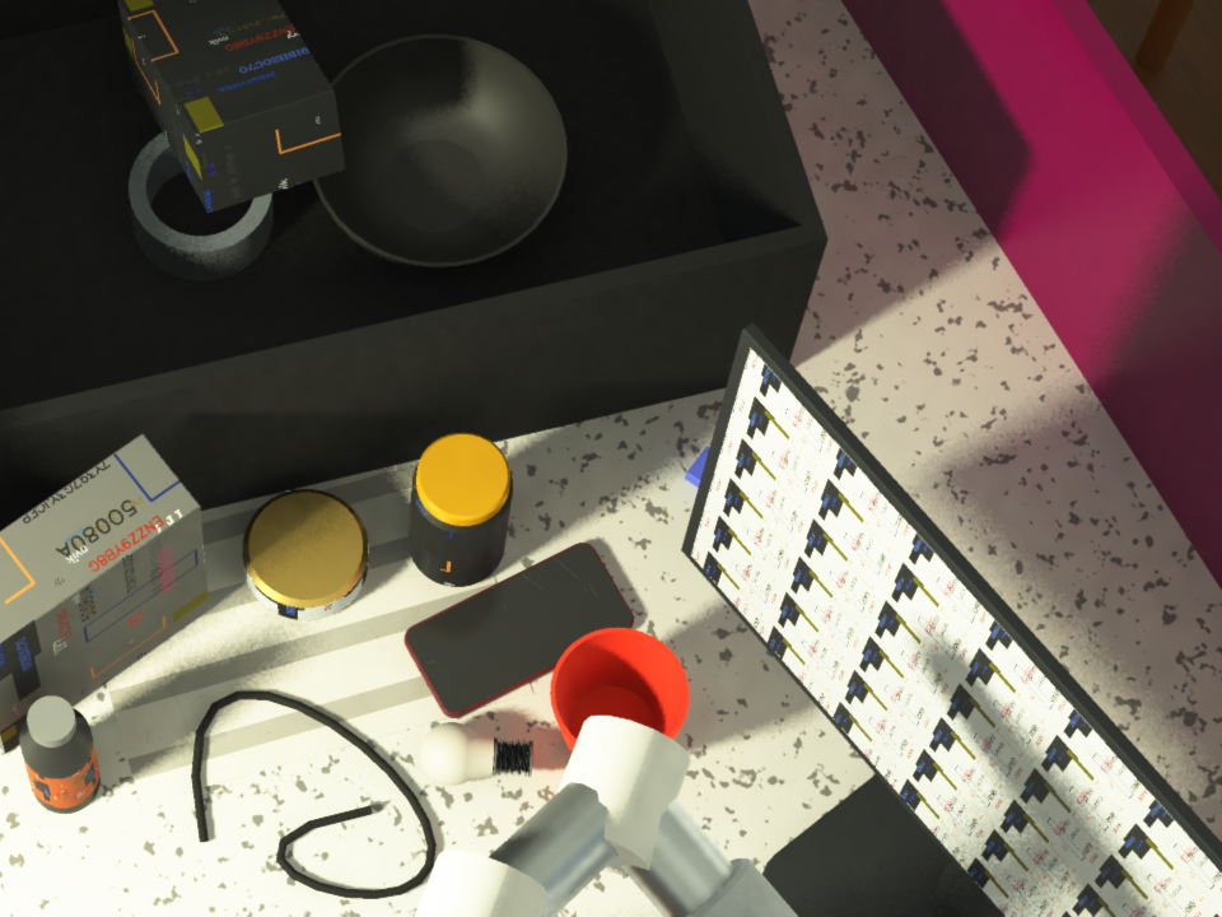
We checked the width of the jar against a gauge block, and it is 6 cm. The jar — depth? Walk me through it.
True span = 6.0 cm (as stated)
Opposite edges: (410, 506), (509, 513)
Apparent span = √((509 - 410)² + (513 - 506)²) = 99 px
Focal length ≈ 3510 px
Depth = focal length × true span / apparent span = 3510 × 6.0 / 99 = 212.7 cm
